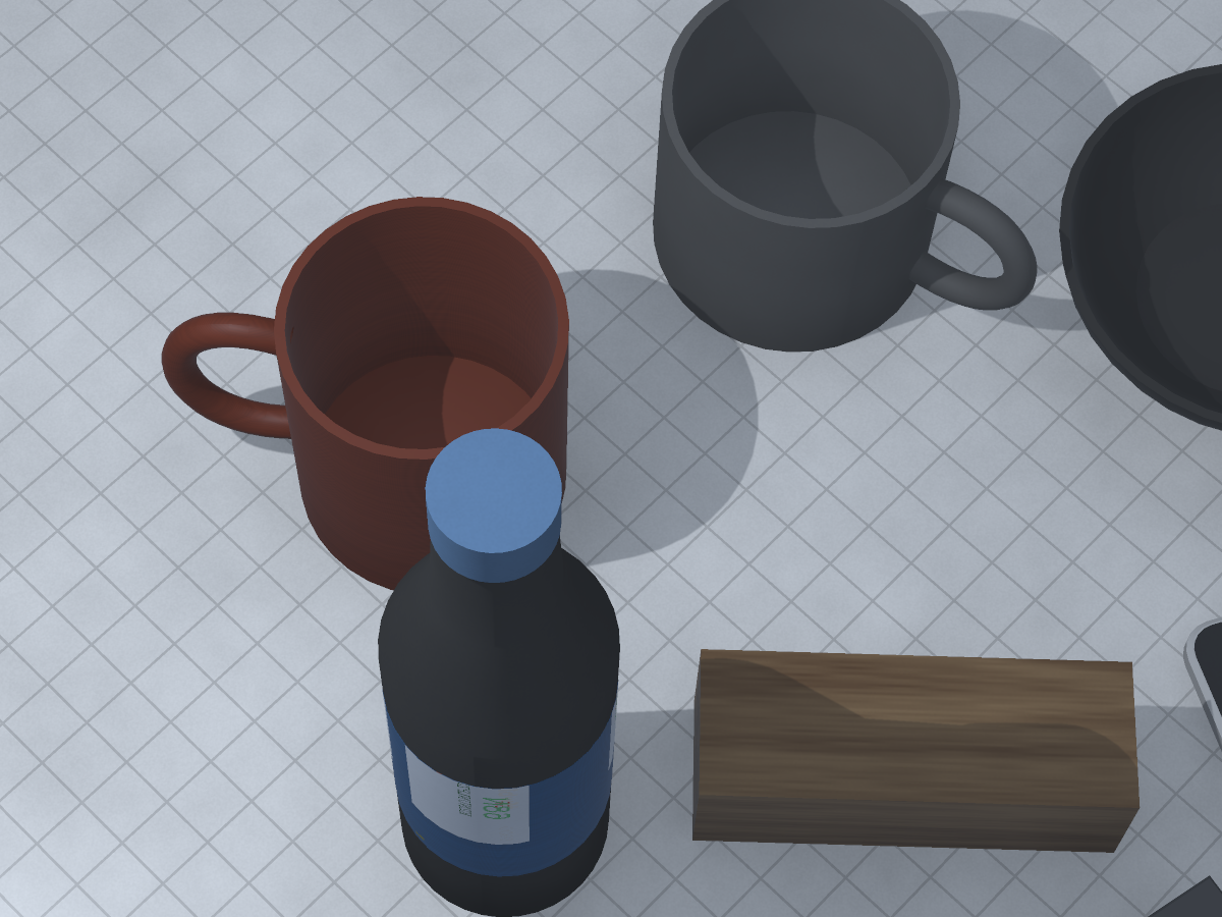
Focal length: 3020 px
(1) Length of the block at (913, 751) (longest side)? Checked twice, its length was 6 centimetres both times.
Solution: 6 centimetres.
